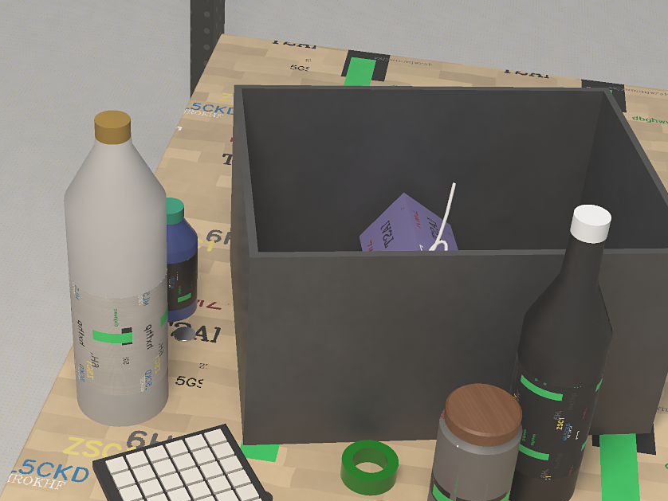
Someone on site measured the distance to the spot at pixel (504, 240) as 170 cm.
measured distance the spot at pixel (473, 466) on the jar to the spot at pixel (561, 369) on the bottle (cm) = 12.5
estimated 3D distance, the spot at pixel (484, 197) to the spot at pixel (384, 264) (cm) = 41
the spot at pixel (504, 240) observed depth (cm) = 170
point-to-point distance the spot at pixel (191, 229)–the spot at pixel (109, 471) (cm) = 32.1
